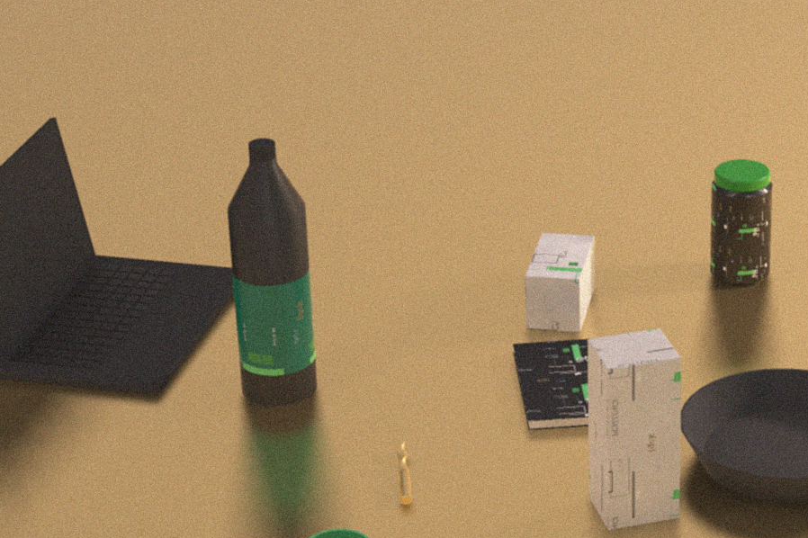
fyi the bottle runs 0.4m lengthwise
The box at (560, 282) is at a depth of 3.7m.
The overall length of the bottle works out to 0.4m.
